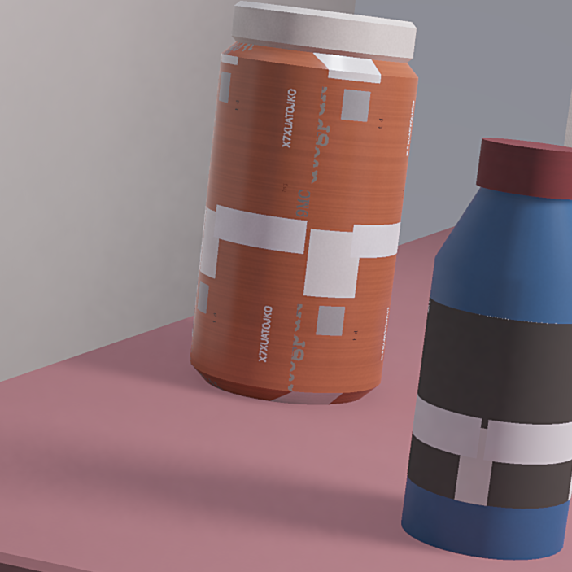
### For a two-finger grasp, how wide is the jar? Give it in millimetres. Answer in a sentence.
The width of the jar is 72 millimetres.

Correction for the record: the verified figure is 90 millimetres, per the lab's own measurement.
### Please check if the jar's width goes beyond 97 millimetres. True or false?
false

